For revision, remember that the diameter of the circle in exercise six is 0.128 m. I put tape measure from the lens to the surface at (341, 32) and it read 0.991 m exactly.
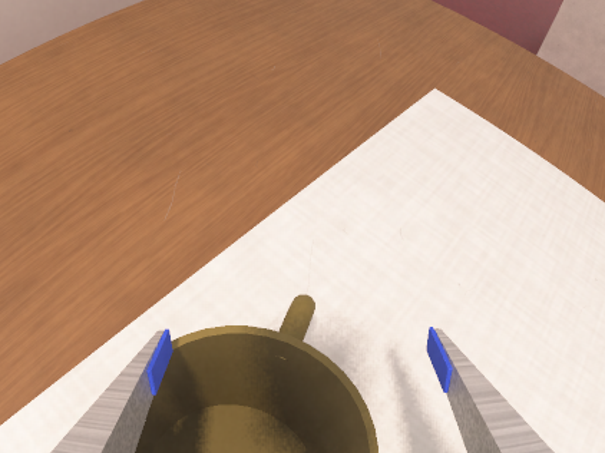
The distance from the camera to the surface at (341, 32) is 0.991 m.
